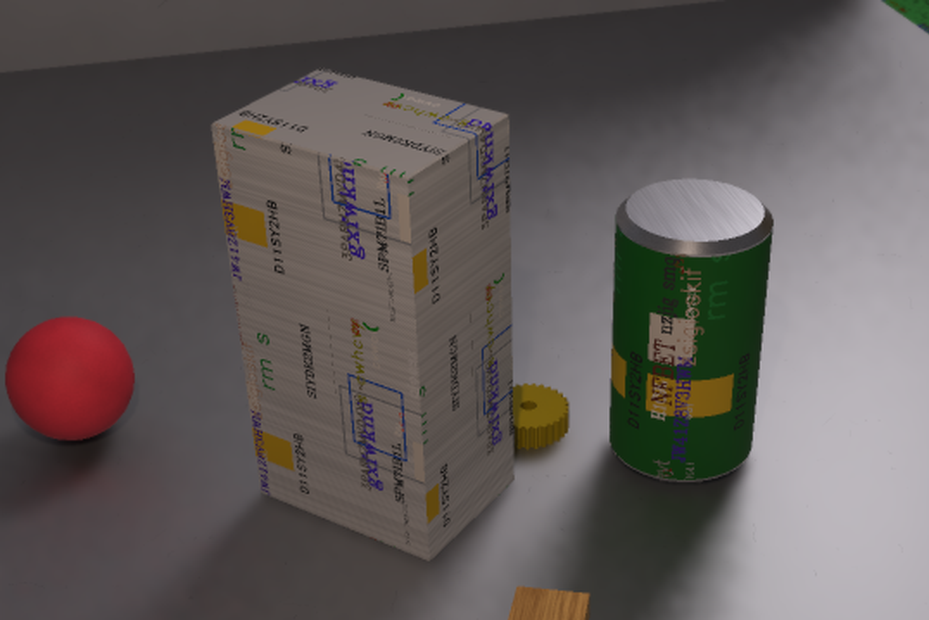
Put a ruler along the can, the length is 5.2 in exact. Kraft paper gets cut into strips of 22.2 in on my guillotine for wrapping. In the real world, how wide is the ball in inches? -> 2.2
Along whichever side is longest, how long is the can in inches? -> 5.2
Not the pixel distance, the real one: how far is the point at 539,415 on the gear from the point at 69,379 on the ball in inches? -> 8.3
